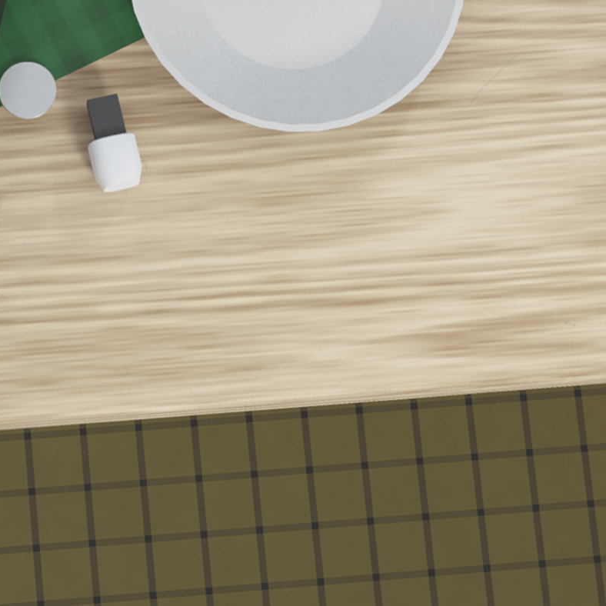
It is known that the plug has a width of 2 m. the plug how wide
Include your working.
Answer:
2 m can't be right, so I'll go by the picture.
Distance from the camera ~ 89.8 cm
Endpoints: (88, 148), (135, 137)
Span in the image = sqrt((135 - 88)**2 + (148 - 137)**2) = 48 px
Focal length ~ 2170 px
Real span = distance from the camera * span in the image / focal length = 89.8 * 48 / 2170 = 2.0 cm
